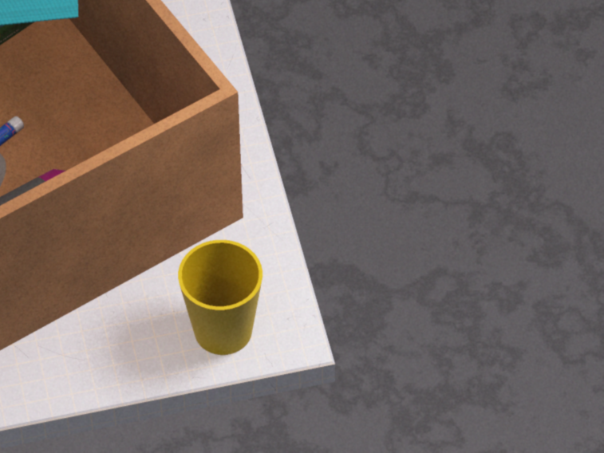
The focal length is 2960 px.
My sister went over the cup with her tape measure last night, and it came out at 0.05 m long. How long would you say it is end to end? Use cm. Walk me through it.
Physical size = 5.0 cm, as given
So the length is 5.0 cm.
